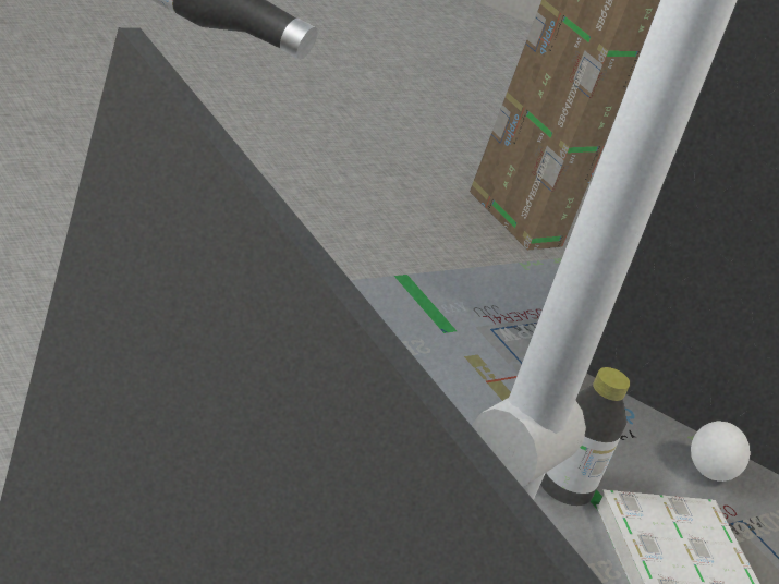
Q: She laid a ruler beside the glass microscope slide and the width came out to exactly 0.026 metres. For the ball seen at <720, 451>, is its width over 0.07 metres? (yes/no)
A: No
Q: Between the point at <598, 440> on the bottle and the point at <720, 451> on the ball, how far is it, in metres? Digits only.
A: 0.17
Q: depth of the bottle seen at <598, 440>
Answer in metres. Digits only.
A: 1.31
